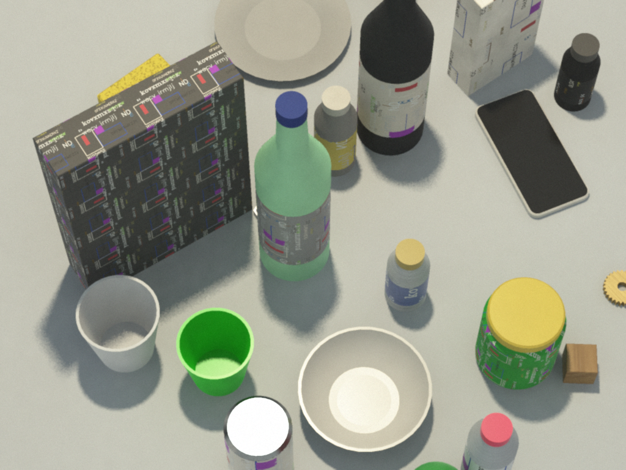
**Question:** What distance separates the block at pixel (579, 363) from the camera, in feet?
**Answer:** 5.6 feet

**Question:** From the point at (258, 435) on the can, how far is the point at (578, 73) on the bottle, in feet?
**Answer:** 1.8 feet

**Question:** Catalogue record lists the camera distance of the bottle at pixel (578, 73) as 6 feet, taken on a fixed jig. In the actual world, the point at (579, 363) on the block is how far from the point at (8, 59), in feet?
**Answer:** 2.4 feet

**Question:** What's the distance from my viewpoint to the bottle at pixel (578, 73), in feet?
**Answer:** 6 feet

